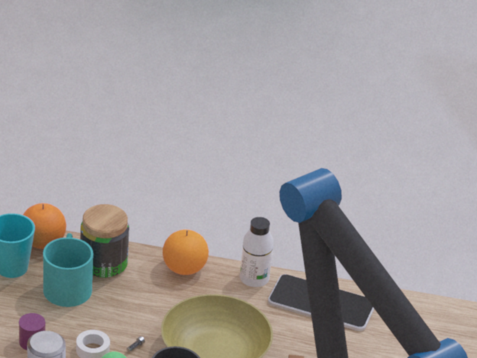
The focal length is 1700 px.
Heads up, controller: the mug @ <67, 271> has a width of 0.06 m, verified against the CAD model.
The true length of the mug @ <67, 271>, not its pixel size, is 0.09 m.
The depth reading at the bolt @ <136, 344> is 2.04 m.
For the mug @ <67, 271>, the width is 0.06 m.
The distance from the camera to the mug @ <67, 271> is 2.06 m.
